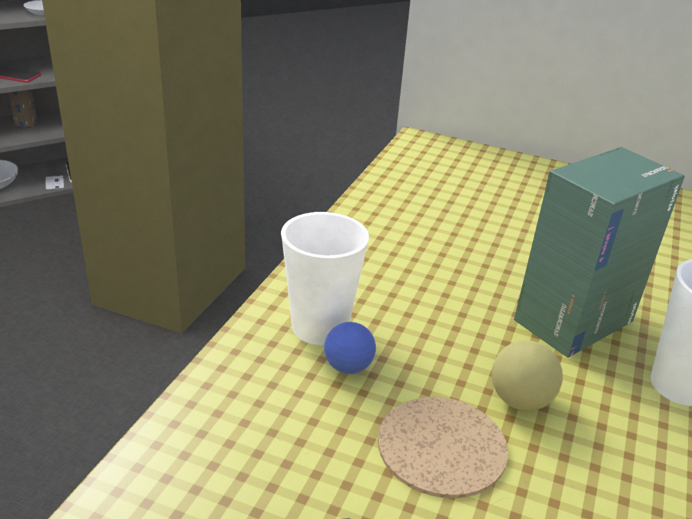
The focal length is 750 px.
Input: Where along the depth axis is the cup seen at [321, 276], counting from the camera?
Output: 597 mm
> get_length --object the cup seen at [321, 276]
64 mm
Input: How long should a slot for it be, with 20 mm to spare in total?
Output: 84 mm
